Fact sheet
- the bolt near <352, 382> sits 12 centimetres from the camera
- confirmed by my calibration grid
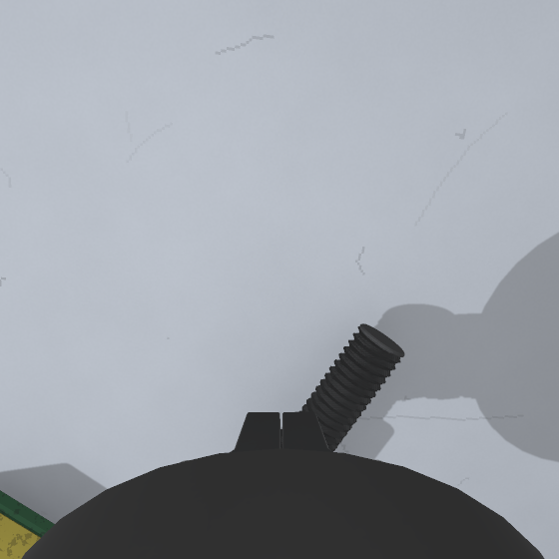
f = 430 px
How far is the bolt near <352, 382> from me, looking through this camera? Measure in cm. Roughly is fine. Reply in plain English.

It's 12 centimetres, as stated.

